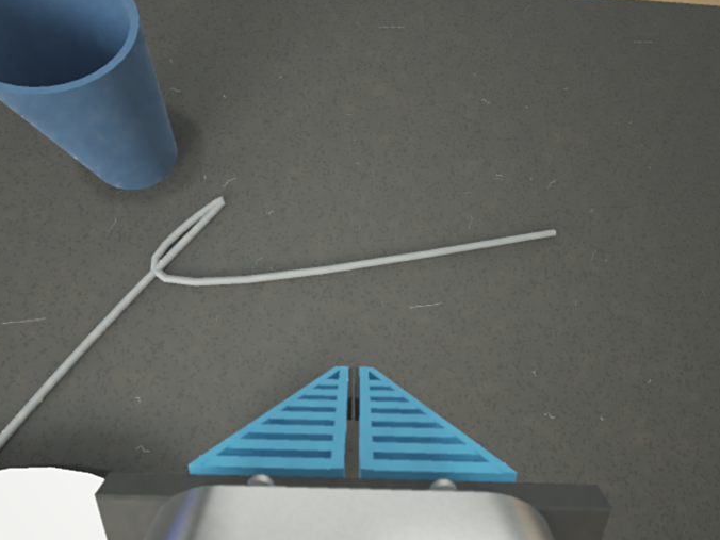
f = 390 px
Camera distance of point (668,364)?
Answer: Approx. 9.3 inches.
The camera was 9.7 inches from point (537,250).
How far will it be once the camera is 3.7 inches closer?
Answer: 6 inches.
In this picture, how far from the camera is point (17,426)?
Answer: Approx. 7 inches.
